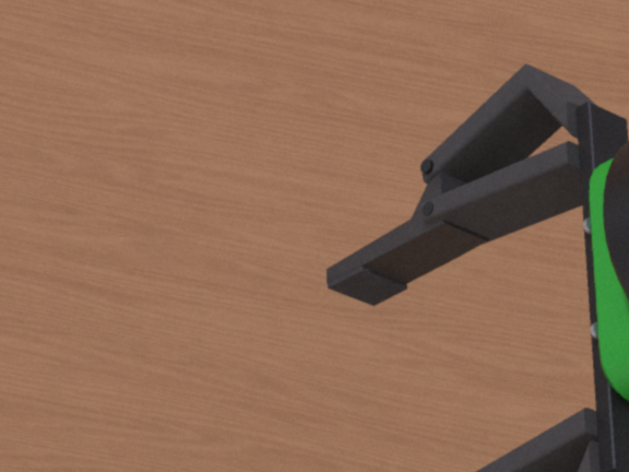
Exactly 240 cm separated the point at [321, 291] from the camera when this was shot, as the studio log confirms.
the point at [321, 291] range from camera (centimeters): 240
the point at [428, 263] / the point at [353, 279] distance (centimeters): 2.9
